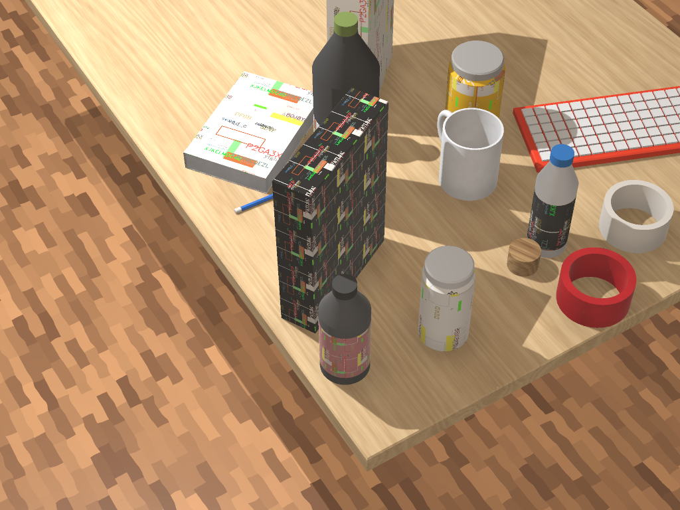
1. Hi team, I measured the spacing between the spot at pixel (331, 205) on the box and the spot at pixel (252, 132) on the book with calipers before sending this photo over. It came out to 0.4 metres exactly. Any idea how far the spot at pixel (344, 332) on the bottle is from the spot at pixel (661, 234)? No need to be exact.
Straight line: 0.5 metres.
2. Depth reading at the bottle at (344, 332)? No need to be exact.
That's 1.6 metres.
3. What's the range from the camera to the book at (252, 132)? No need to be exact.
The camera is 2 metres from the book at (252, 132).
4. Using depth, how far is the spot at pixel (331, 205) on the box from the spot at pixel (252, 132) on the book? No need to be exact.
It comes to 0.4 metres.
